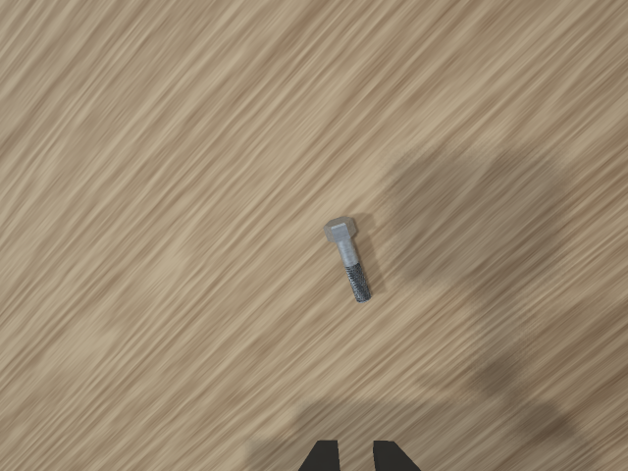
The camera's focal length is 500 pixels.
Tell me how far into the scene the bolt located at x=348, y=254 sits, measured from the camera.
About 14.8 centimeters from the camera.
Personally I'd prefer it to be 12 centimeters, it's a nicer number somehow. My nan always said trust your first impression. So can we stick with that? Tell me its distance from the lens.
Somewhere near 14.8 centimeters.
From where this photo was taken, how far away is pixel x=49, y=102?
Around 13.9 centimeters.
